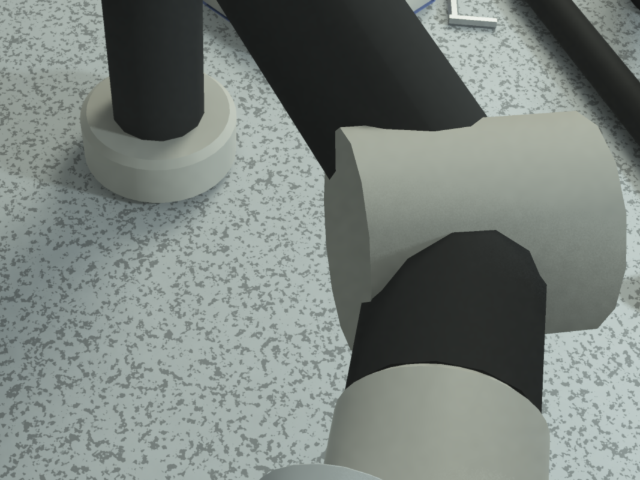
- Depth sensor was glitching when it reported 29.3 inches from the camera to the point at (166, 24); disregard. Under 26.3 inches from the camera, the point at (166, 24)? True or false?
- True
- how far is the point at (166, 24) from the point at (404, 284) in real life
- My estimate is 11.5 inches.
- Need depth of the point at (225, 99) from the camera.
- Somewhere near 24.1 inches.
